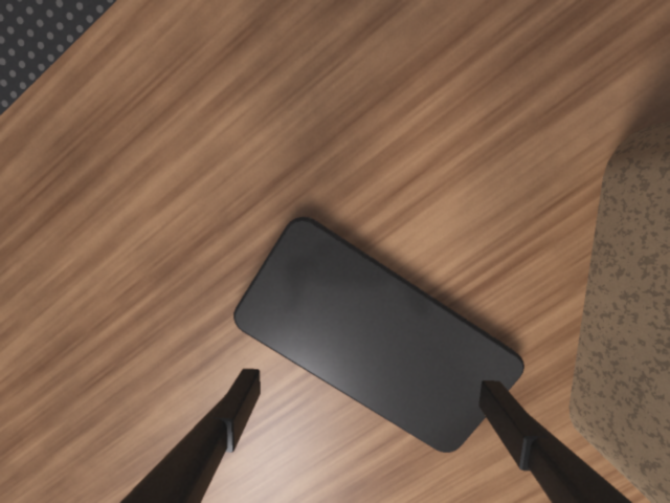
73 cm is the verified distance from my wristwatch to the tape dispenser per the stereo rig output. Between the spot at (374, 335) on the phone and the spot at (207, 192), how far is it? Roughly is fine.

Approx. 11 cm

